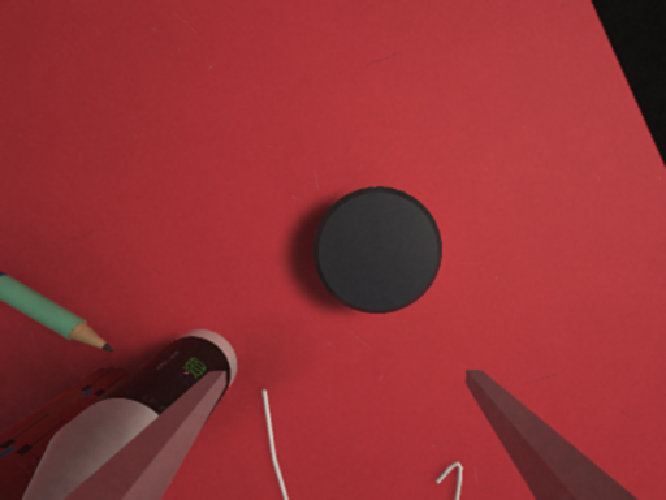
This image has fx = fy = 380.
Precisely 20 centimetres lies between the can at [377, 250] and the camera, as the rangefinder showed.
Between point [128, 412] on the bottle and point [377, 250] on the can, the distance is 13 centimetres.
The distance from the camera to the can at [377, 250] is 20 centimetres.
